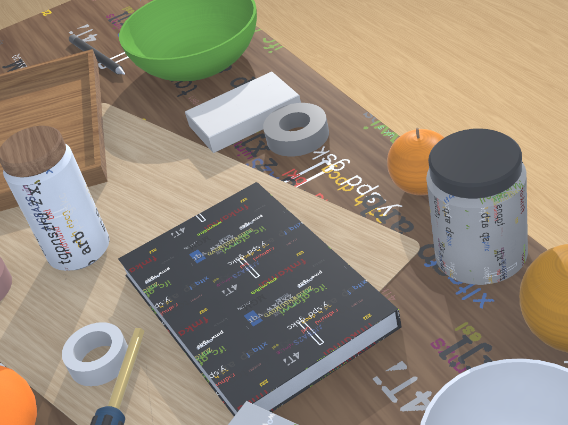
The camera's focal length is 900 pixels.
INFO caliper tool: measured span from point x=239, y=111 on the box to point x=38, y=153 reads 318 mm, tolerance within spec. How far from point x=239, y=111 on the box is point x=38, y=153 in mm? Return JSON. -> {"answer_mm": 318}
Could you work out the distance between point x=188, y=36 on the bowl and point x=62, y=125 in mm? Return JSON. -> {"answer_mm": 249}
